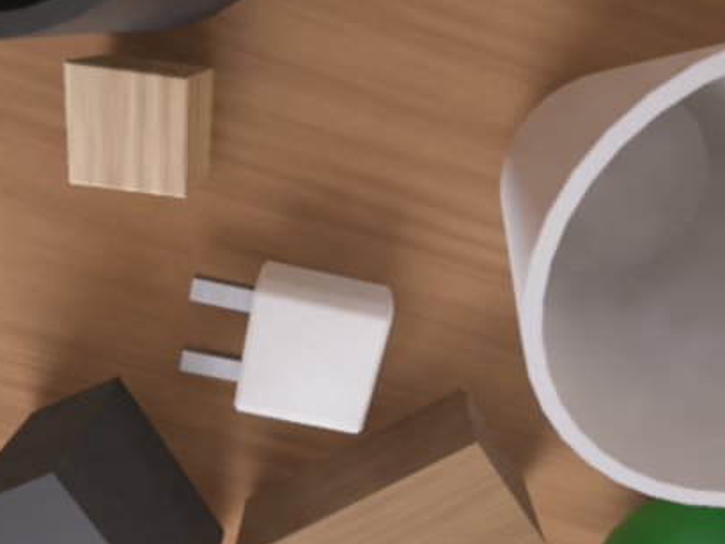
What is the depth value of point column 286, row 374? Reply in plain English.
The camera sees point column 286, row 374 at a depth of 7 inches.
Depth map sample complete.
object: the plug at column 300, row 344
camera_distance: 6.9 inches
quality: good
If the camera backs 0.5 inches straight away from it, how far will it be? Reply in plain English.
It works out to 7.4 inches.
